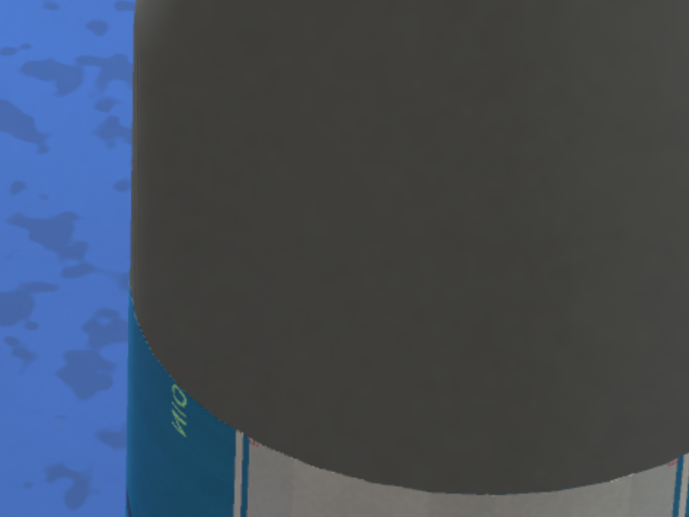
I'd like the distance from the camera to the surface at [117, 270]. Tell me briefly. 83.4 cm, roughly.
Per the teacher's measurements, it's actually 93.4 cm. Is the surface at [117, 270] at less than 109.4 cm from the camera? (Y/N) Y.
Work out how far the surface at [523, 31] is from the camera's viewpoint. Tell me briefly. Depth: 59.1 cm.
